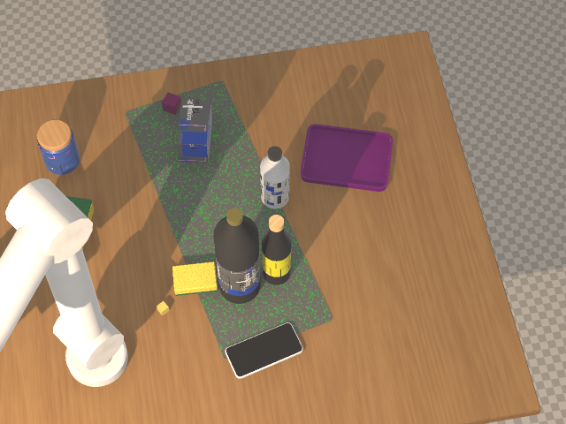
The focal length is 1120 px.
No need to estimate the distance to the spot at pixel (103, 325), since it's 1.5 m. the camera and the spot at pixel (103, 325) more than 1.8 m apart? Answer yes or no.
No.

